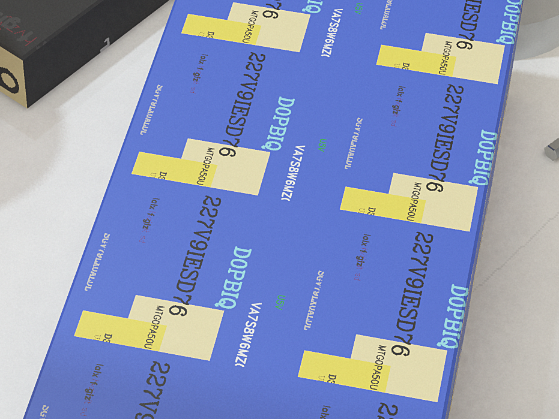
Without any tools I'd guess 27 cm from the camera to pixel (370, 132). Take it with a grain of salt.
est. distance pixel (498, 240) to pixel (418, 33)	7 cm.
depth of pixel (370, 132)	51 cm.
